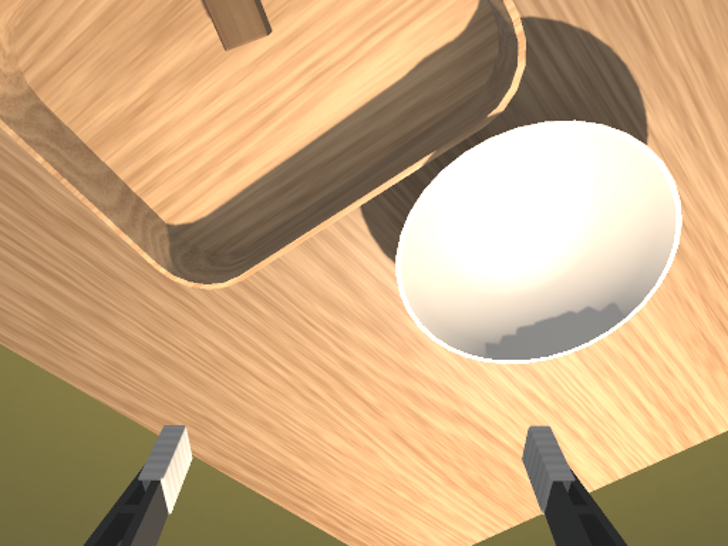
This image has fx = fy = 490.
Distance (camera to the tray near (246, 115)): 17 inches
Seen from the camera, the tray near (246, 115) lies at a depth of 17 inches.
